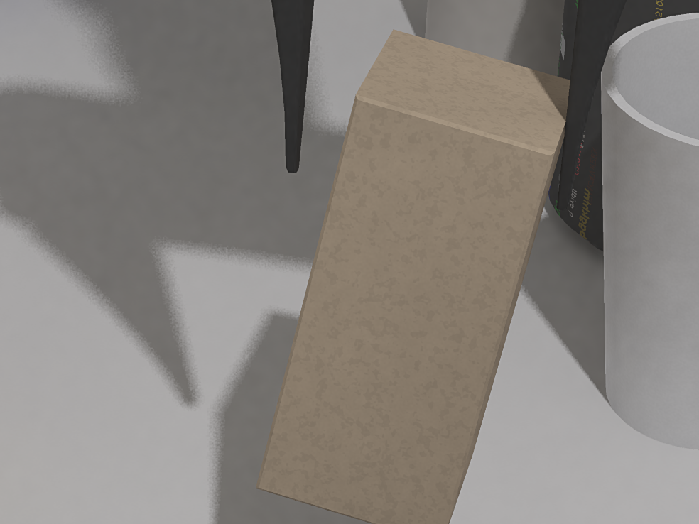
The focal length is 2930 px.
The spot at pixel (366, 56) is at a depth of 0.98 m.
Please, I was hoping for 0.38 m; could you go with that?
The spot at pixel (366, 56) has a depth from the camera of 0.98 m.
